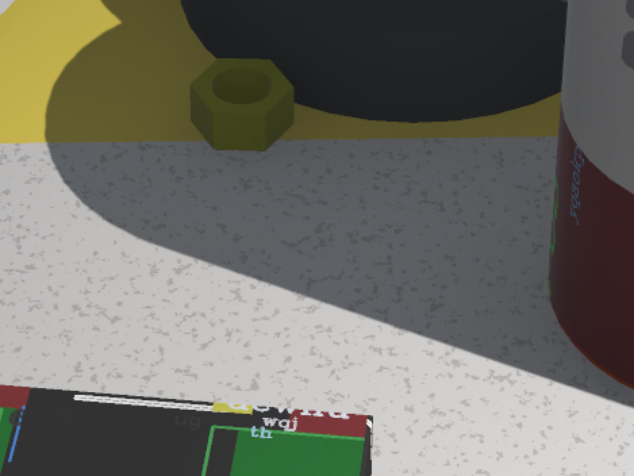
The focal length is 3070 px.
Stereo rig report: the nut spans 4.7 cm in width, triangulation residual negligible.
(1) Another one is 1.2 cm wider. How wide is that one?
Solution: 5.9 cm
